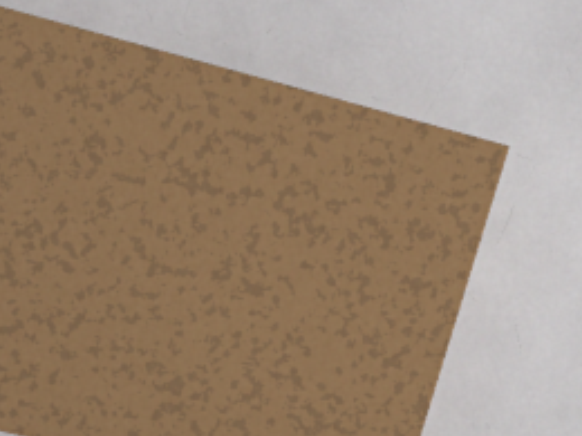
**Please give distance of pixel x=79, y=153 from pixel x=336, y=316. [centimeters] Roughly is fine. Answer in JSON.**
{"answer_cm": 11}

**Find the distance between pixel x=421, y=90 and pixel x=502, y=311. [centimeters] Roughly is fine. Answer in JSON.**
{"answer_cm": 10}

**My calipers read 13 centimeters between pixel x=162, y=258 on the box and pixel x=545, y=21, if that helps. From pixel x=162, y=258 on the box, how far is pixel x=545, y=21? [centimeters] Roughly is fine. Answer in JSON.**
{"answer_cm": 13}

